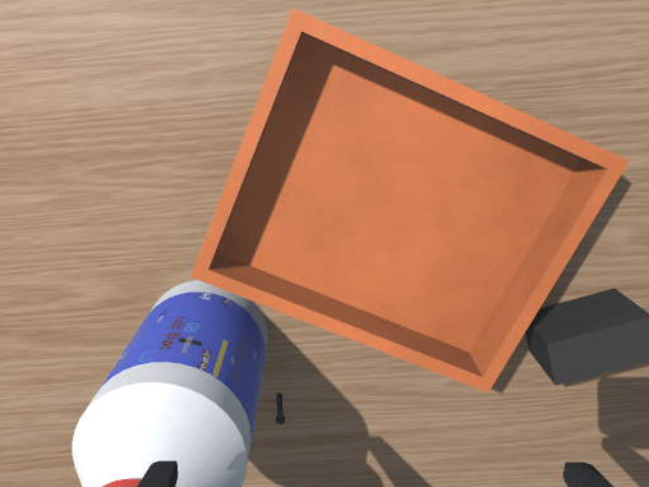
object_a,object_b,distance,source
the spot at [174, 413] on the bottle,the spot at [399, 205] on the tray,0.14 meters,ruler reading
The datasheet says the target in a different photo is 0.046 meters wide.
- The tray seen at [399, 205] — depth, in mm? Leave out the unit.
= 264
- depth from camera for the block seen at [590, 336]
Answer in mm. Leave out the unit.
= 254
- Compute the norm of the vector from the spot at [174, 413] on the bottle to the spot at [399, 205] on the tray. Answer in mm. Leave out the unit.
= 140
